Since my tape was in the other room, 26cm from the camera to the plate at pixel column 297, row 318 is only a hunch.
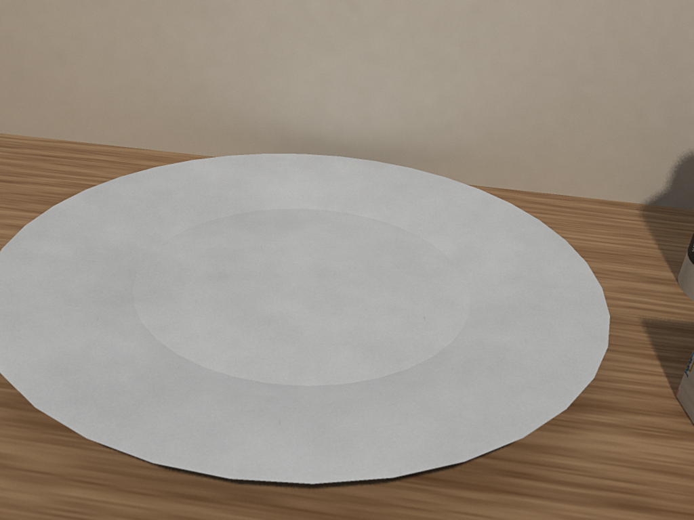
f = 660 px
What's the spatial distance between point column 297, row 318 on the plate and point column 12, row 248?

12.5cm

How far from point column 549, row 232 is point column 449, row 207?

5.5cm

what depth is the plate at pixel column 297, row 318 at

26.8cm

